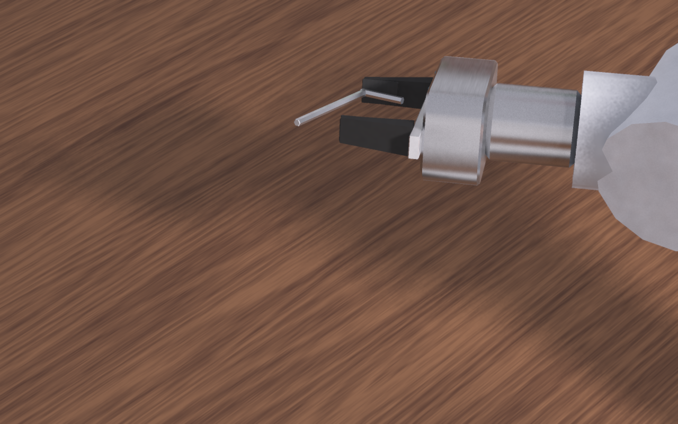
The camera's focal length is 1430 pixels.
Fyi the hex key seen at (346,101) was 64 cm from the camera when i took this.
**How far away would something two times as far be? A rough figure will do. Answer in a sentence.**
It works out to 128 cm.

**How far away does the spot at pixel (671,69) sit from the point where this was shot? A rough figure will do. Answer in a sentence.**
The camera sees the spot at pixel (671,69) at a depth of 60 cm.

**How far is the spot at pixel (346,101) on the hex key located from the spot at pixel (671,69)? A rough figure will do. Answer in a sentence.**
A string stretched from the spot at pixel (346,101) on the hex key to the spot at pixel (671,69) would measure 14 cm.

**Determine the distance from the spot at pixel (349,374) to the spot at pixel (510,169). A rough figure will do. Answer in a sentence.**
The Euclidean distance from the spot at pixel (349,374) to the spot at pixel (510,169) measures 19 cm.

